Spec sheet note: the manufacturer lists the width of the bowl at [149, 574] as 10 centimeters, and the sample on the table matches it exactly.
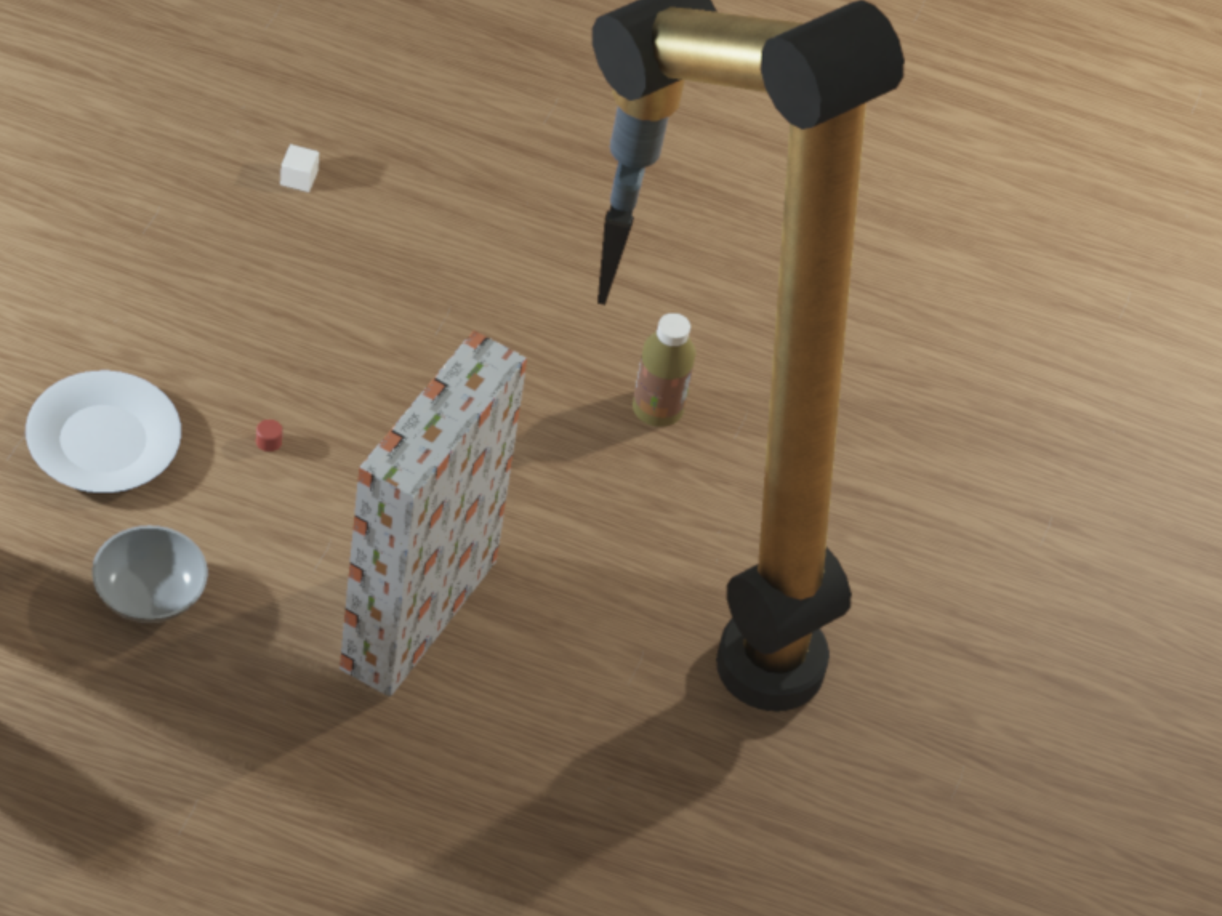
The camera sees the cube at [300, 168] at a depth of 357 centimeters.
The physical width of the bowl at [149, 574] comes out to 10 centimeters.
